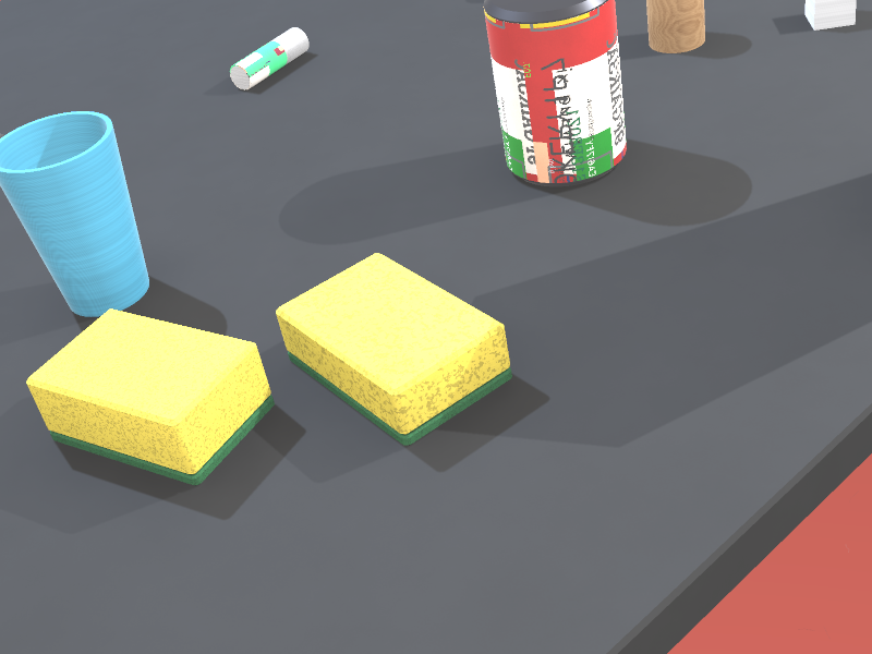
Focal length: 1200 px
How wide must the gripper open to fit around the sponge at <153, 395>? 7.1 centimeters
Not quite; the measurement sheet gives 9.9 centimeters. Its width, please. 9.9 centimeters
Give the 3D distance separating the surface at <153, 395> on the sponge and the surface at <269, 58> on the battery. 60.2 centimeters
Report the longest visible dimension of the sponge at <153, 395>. 14.7 centimeters
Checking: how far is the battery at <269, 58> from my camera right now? 126.8 centimeters
